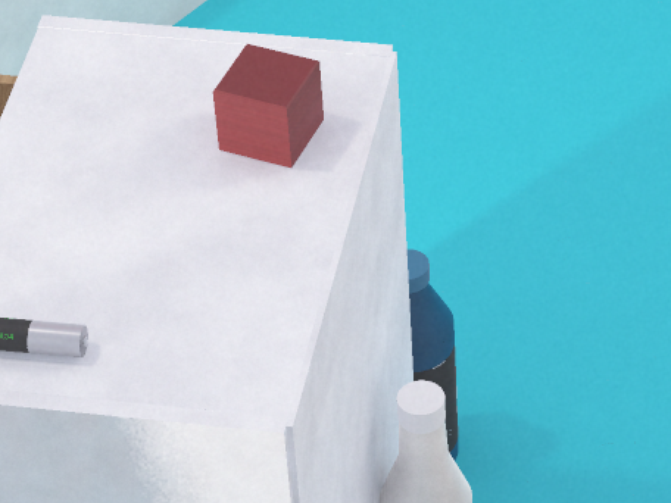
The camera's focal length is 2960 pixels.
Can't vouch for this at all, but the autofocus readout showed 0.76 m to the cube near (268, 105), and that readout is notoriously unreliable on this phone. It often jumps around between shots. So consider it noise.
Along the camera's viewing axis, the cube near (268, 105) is 1.71 m out.
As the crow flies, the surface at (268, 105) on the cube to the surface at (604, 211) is 0.64 m.
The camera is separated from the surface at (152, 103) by 1.79 m.
